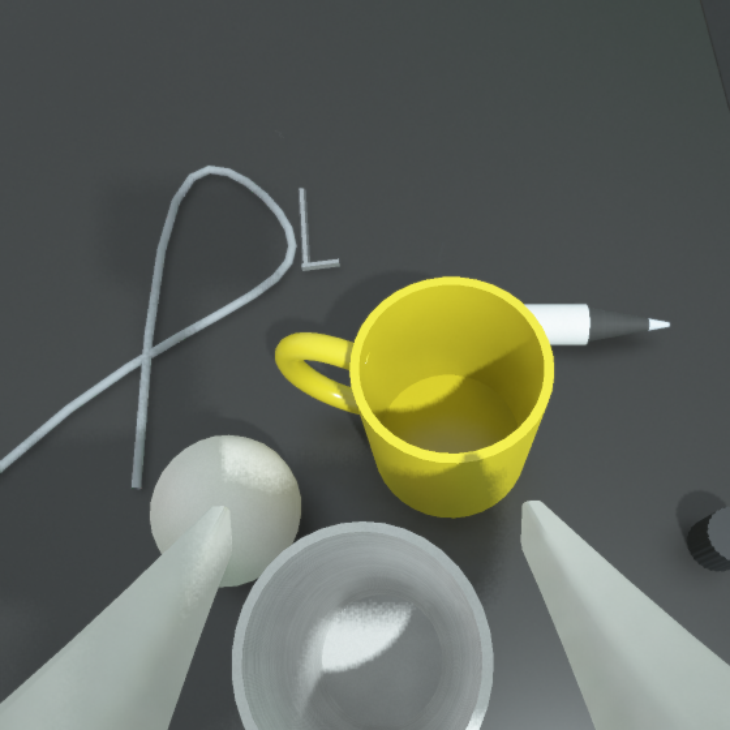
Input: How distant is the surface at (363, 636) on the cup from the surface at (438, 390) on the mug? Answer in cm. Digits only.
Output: 10.6
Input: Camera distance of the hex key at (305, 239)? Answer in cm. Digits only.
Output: 34.3
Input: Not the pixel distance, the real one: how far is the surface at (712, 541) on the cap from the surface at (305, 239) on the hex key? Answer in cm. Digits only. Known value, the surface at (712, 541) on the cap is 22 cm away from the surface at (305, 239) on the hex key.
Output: 22
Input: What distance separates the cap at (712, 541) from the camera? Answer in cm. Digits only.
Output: 24.8
